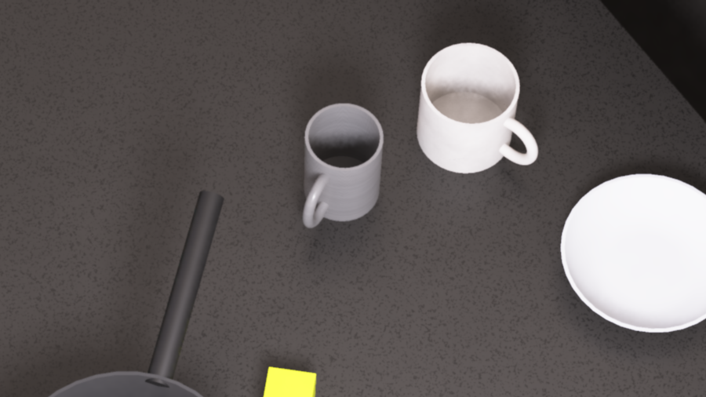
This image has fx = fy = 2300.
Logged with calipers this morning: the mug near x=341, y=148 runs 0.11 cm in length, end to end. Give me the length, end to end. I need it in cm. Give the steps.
0.11 cm can't be right, so I'll go by the picture.
Distance ~ 208.1 cm
Opposite edges: (342, 220), (344, 103)
Size in pixels = sqrt((344 - 342)**2 + (220 - 103)**2) = 117 px
Physical size = distance * size in pixels / focal length = 208.1 * 117 / 2300 = 10.6 cm
